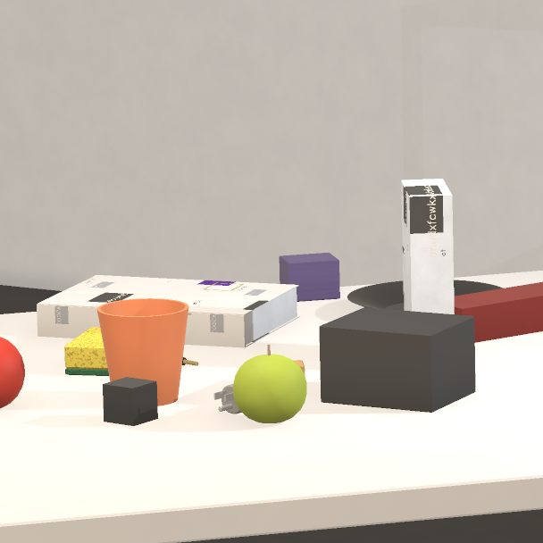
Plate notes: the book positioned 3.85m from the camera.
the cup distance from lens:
3.57m
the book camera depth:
3.85m
